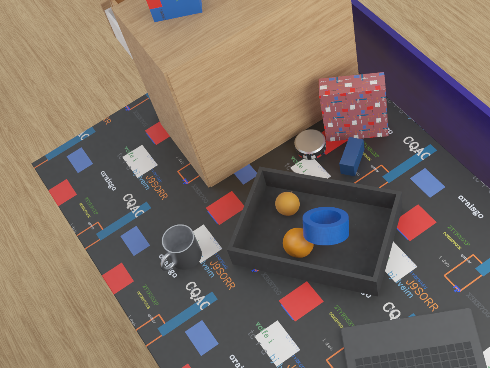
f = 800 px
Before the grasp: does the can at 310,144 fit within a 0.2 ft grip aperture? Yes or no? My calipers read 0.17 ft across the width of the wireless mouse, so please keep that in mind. no
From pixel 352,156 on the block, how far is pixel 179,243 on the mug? around 1.7 ft
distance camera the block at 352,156 around 7 ft
